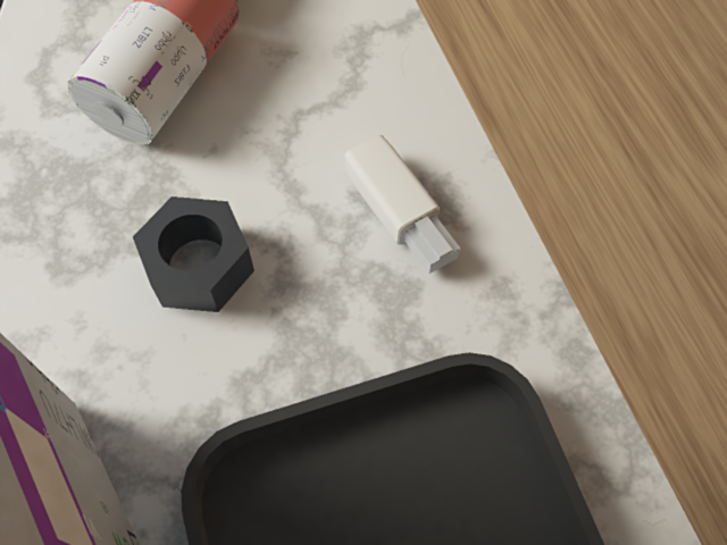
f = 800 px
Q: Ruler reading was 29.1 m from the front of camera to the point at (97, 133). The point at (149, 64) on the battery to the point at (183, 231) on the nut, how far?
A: Straight line: 5.7 centimeters.
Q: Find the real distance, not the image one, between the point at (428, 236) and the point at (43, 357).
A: Around 12.8 centimeters.
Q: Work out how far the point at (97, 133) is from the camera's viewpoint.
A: About 29.1 centimeters, going by the photo. Is 29.1 m a typo?
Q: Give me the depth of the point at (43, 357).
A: 25.2 centimeters or so.
